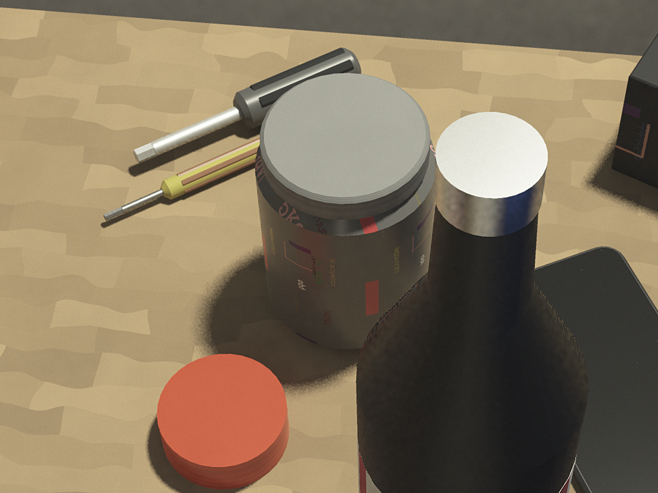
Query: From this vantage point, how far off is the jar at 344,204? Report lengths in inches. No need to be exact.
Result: 25 in
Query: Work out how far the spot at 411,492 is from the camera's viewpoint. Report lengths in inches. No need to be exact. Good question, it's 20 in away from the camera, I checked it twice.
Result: 20 in
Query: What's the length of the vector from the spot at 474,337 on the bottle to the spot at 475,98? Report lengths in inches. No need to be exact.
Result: 15 in
